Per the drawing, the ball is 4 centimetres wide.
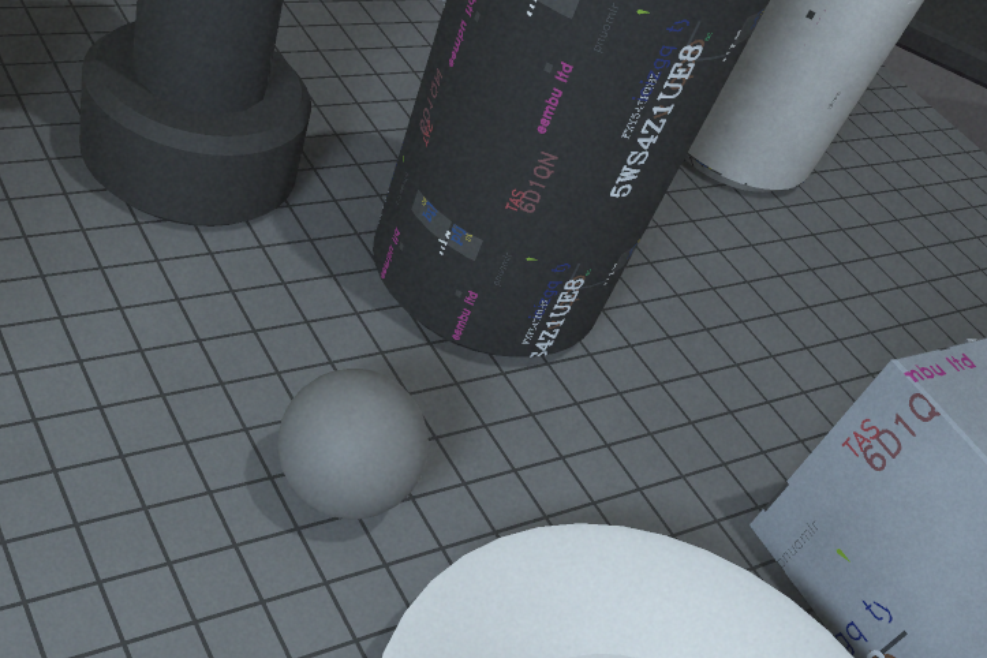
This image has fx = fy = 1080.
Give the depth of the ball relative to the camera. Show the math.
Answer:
True span = 4.0 cm (your figure)
Edges: (277, 443), (427, 443)
Span in the image = 427 − 277 = 150 px
Distance = focal length × true span / span in the image = 1080 × 4.0 / 150 = 28.8 cm
